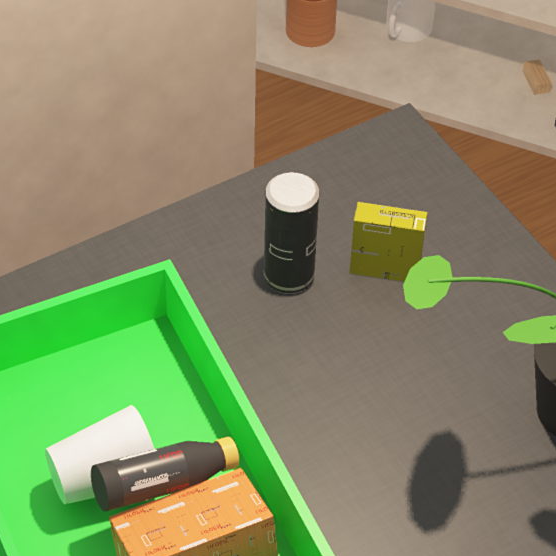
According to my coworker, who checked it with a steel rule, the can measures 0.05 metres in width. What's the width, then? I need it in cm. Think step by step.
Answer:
Physical size = 5.0 cm (given)
No estimate is needed, so the answer is 5.0 cm.
